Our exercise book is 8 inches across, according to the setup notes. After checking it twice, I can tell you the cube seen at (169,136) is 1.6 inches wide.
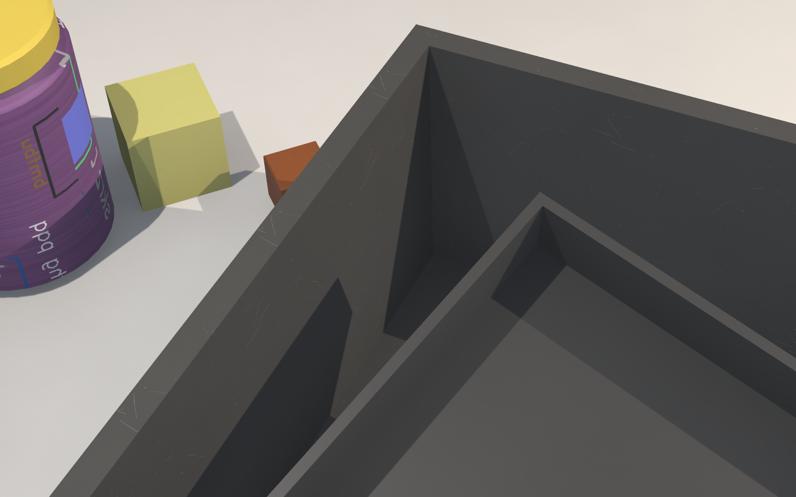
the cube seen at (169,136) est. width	1.6 inches
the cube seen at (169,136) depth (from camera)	19.5 inches
